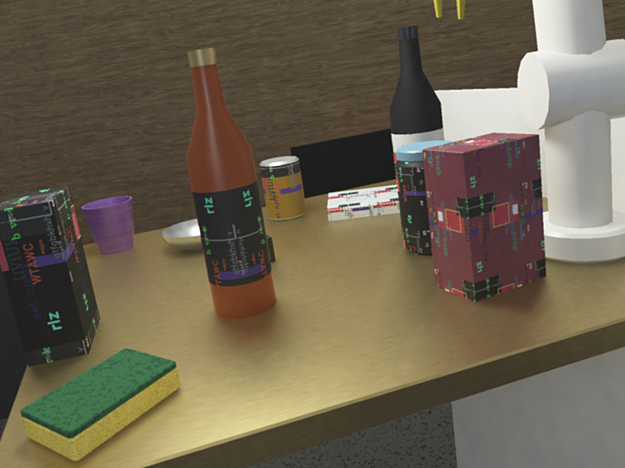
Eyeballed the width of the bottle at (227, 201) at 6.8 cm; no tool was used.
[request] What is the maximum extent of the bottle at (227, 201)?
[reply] 30.1 cm
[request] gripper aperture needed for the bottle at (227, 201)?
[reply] 7.4 cm
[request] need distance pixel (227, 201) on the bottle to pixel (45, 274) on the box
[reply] 20.4 cm
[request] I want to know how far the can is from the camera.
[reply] 101 cm
